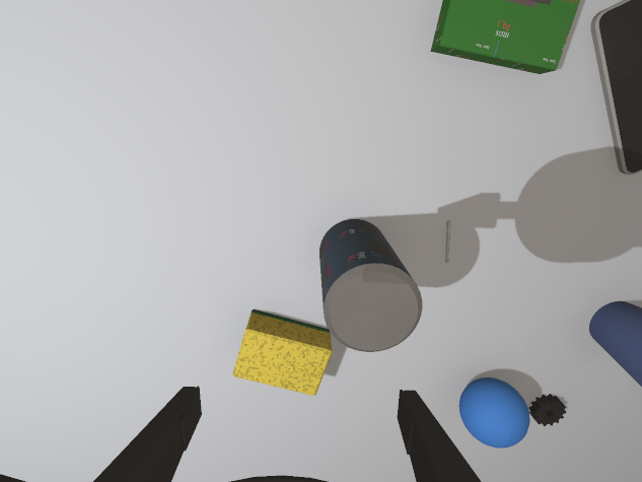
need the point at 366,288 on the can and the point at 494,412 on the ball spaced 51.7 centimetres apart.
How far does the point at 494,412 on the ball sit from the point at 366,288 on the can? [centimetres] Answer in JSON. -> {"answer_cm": 22.9}
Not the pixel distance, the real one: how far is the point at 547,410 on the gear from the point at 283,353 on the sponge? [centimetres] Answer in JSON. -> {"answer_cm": 31.5}
